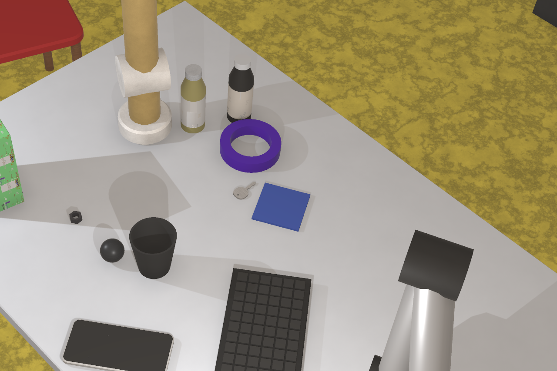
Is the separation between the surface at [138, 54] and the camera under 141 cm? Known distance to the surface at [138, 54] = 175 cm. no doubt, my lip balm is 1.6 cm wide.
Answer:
No.
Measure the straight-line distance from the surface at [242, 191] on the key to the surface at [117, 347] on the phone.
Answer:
Straight line: 42 cm.
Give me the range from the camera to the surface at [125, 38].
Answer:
The depth is 174 cm.
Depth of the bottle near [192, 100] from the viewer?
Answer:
That's 187 cm.
